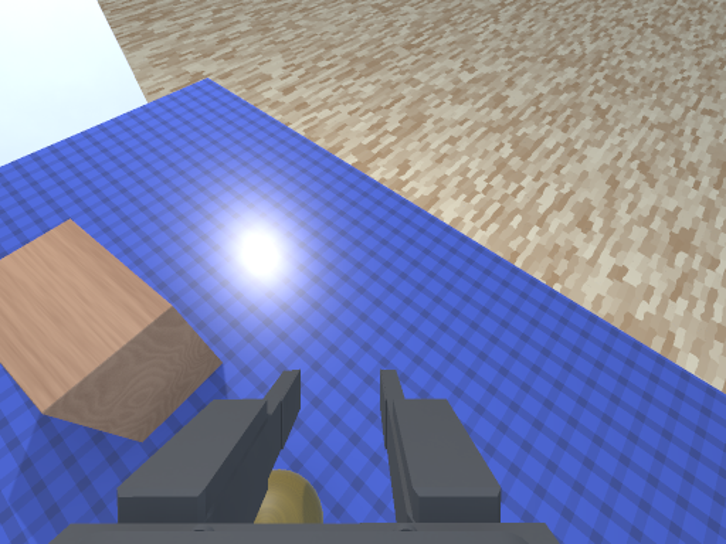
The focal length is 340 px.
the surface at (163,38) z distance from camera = 1742 mm
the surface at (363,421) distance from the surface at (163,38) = 2239 mm
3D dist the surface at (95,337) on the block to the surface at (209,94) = 322 mm
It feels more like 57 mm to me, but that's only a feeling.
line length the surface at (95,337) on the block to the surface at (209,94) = 322 mm
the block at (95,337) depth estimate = 138 mm
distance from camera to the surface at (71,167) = 297 mm
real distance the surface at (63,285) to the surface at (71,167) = 212 mm
